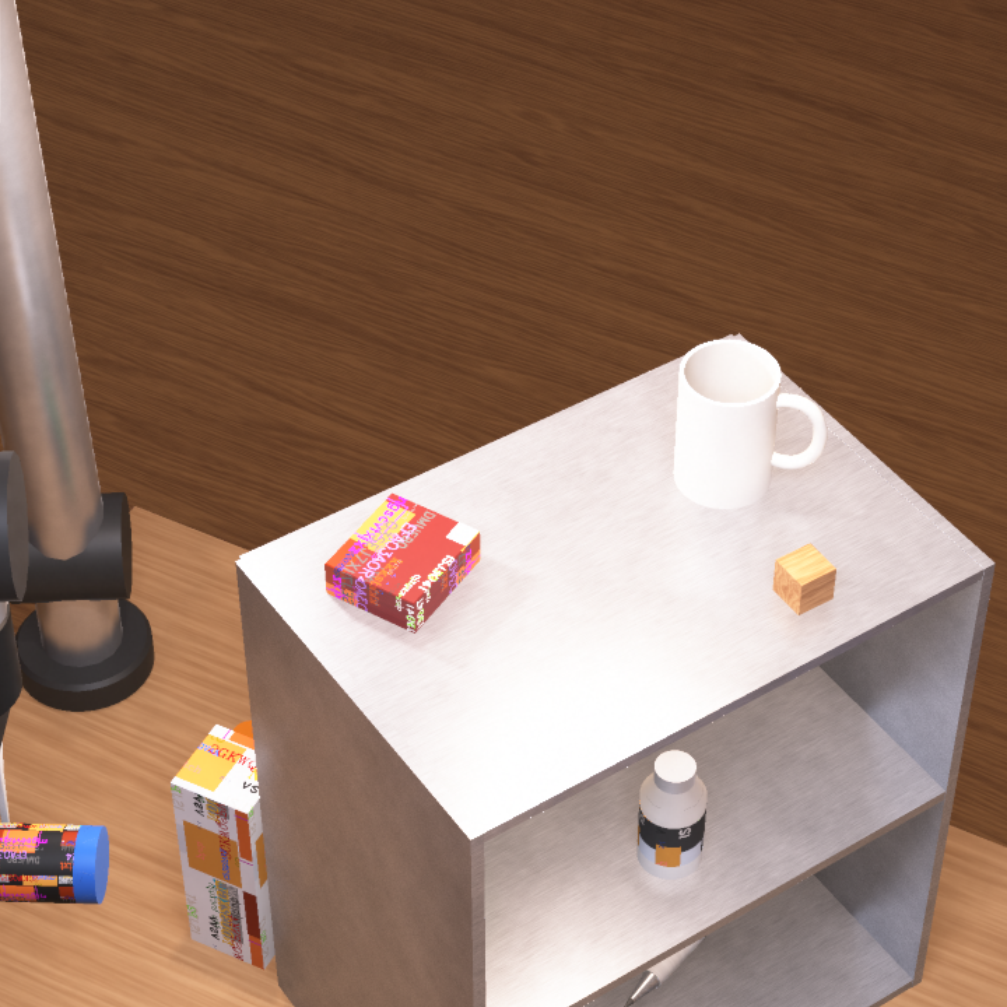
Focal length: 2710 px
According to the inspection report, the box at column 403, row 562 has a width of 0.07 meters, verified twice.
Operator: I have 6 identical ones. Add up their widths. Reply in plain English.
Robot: It works out to 0.42 meters.
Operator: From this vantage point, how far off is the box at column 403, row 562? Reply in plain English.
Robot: The camera sees the box at column 403, row 562 at a depth of 1.63 meters.
